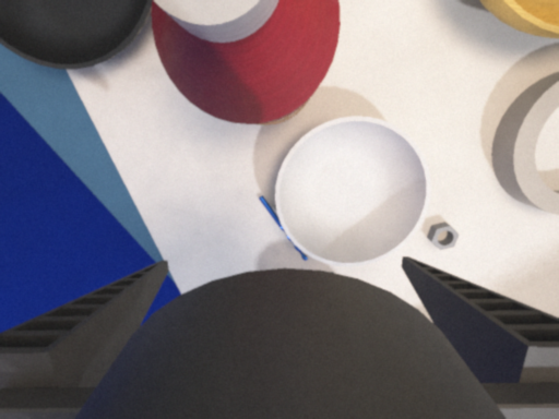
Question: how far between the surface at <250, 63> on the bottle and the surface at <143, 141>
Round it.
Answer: 0.19 m

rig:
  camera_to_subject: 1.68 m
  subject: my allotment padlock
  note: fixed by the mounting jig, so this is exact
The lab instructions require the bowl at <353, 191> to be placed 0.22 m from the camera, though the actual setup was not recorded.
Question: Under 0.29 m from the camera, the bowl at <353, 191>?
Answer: yes

